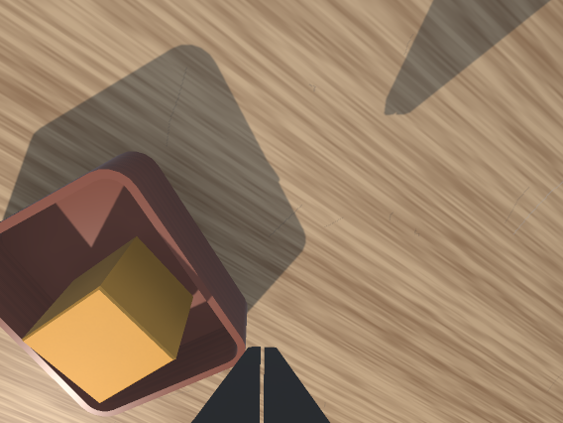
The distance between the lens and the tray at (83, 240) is 136 mm.
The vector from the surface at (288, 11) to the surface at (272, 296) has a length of 113 mm.
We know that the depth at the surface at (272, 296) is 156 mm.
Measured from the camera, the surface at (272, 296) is 156 mm away.
